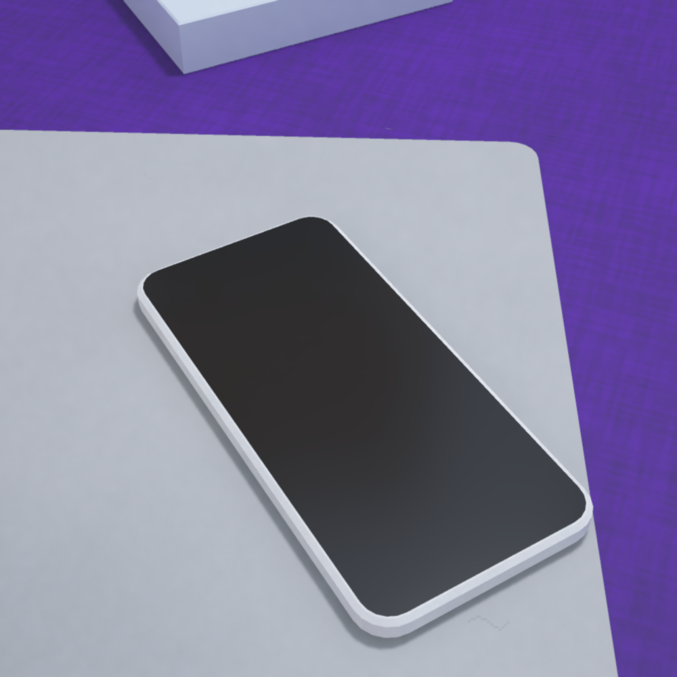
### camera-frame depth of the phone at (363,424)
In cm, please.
31.5 cm

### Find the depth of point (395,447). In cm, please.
30.9 cm

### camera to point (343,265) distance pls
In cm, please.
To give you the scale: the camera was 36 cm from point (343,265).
36 cm

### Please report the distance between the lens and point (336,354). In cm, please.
33.1 cm

